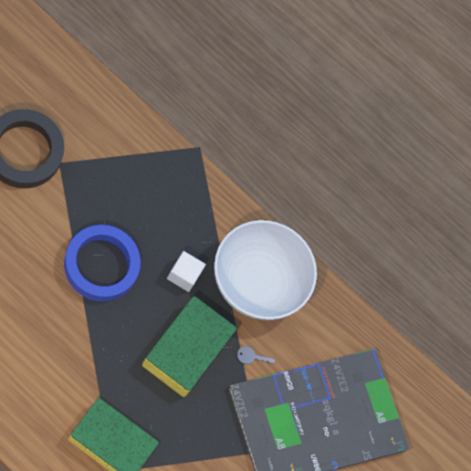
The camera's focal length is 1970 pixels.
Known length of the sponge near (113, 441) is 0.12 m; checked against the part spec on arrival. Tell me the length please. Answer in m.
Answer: 0.12 m
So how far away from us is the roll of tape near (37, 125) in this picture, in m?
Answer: approximately 3.32 m
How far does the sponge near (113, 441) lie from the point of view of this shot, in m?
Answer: approximately 3.14 m
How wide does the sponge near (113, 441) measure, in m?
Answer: approximately 0.08 m
